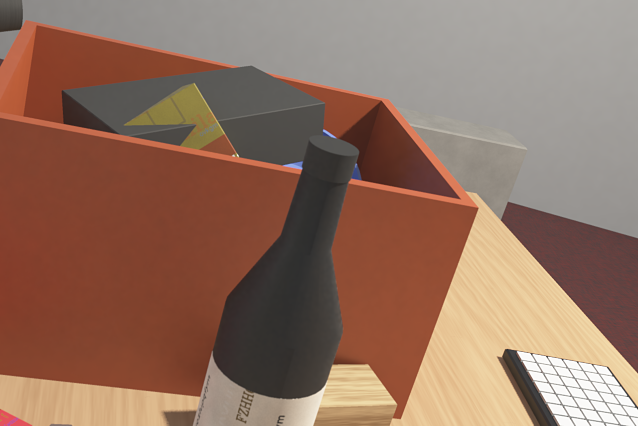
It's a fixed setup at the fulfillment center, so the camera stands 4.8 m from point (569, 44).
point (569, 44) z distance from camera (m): 4.8
